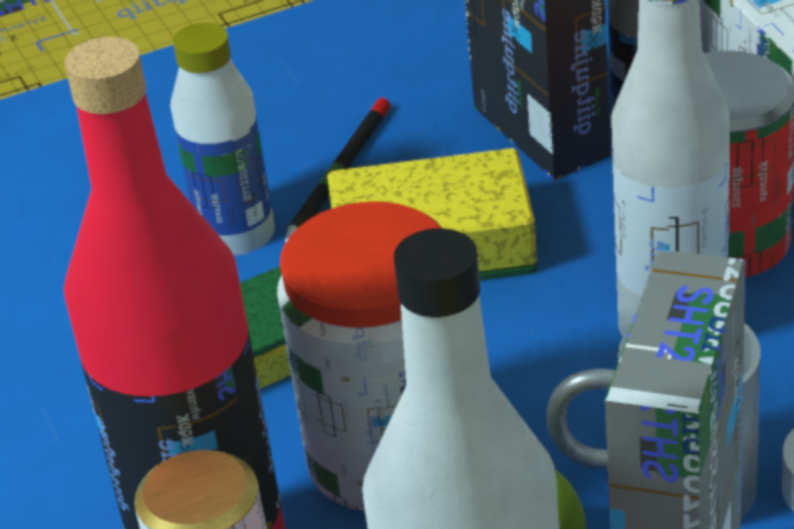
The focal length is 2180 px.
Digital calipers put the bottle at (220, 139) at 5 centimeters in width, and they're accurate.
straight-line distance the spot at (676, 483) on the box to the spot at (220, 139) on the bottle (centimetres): 48
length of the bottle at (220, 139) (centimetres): 15
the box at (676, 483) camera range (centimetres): 98
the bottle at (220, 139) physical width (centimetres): 5
